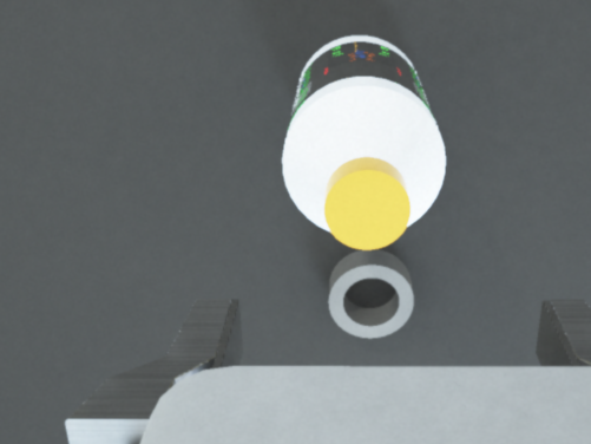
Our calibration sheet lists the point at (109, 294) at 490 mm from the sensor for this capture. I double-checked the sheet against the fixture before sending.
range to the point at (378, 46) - 382 mm
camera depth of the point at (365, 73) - 324 mm
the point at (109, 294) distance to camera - 490 mm
